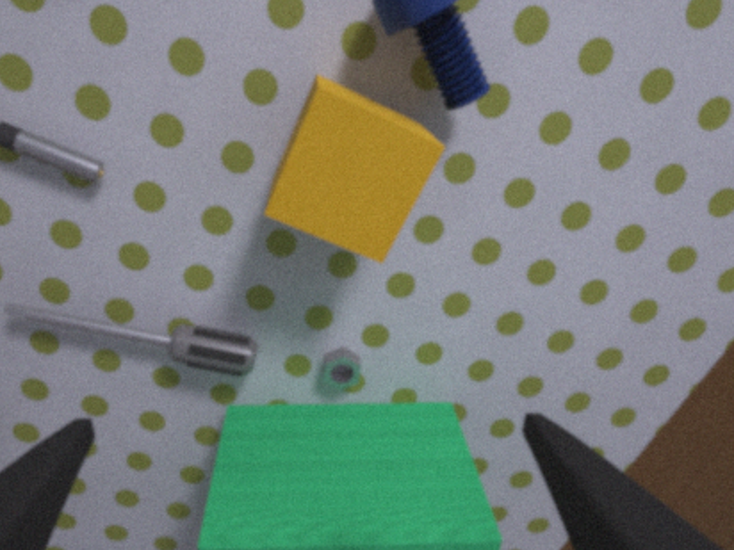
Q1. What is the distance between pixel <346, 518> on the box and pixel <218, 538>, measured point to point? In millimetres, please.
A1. 56 mm

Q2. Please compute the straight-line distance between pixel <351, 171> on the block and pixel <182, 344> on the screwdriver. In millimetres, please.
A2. 128 mm

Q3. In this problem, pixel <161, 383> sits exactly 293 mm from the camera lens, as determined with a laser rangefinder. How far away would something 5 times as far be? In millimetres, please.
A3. 1465 mm

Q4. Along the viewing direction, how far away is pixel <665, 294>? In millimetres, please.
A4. 299 mm

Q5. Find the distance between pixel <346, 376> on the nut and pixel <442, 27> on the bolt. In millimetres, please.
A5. 179 mm

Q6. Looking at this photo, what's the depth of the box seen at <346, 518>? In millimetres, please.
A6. 237 mm

